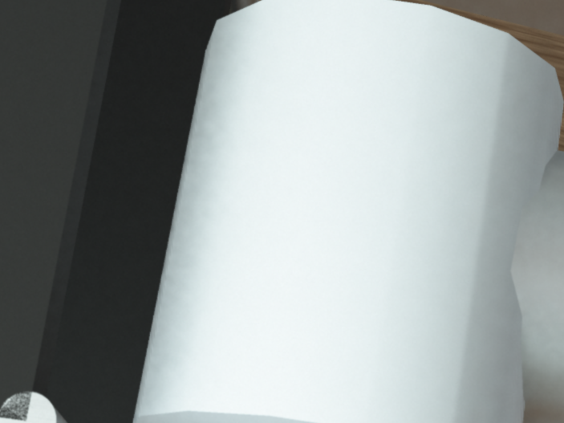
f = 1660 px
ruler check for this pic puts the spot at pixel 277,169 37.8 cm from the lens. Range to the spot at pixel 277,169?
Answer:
37.8 cm
